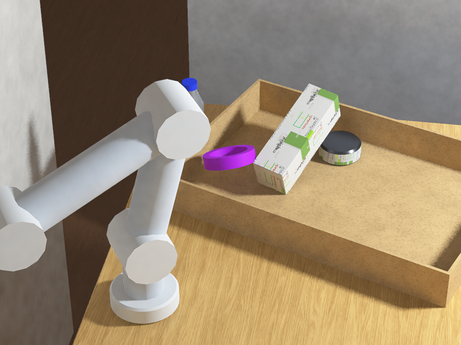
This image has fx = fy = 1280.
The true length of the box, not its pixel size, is 0.23 m.
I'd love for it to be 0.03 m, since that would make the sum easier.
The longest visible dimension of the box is 0.23 m.
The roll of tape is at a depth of 2.43 m.
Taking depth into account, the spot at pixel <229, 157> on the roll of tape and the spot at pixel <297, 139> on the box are 0.14 m apart.
